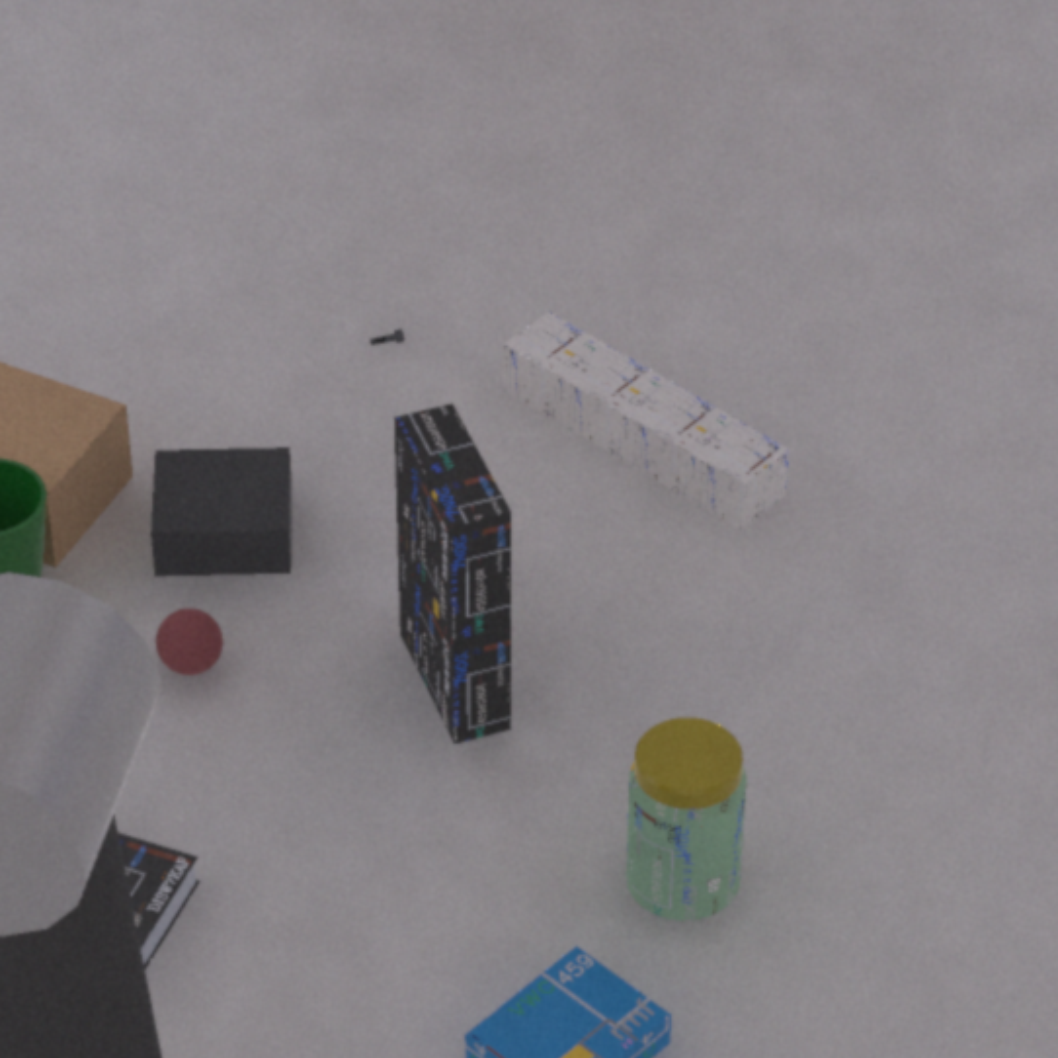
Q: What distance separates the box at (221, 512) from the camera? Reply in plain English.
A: Looks like 7.4 feet.
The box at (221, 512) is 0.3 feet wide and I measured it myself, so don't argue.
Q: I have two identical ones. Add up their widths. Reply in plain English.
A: Going by the figure you gave, it's 0.6 feet.
